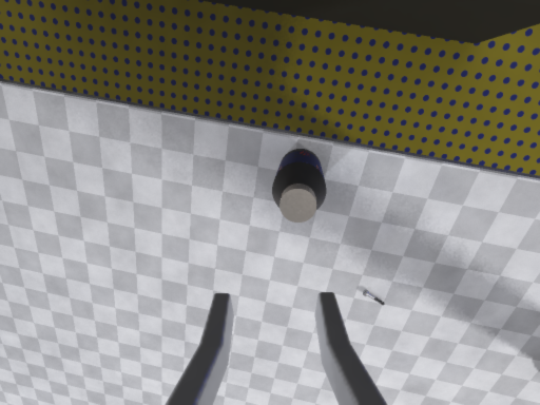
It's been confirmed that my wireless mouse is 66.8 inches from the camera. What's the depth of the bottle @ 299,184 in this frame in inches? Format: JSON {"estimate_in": 8.6}
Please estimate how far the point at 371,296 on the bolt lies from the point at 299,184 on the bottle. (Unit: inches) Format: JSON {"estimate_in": 9.6}
